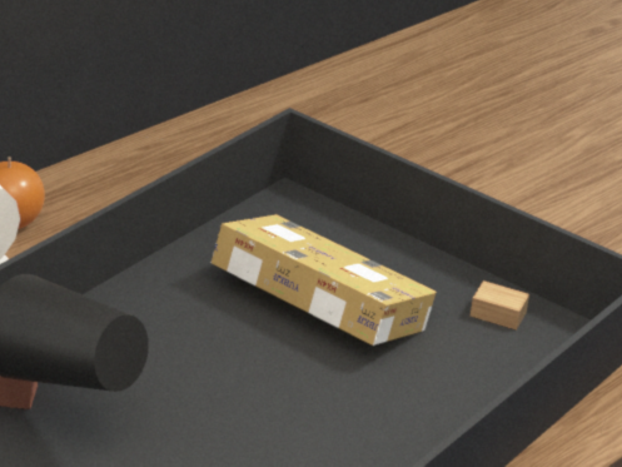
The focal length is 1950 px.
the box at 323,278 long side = 0.19 m
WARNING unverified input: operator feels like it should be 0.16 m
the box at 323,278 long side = 0.19 m
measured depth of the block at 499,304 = 1.68 m
